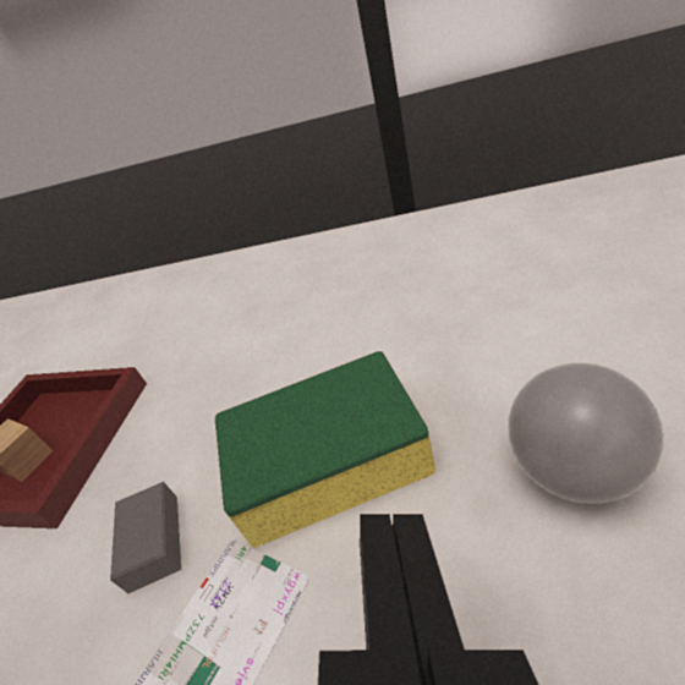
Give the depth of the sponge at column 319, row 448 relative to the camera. Looks like 24.8 cm.
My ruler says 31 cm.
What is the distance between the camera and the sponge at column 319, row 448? 31 cm, as you mentioned.
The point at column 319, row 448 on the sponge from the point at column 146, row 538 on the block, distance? I get 13.5 cm.
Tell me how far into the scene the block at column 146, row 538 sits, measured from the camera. That's 31.9 cm.
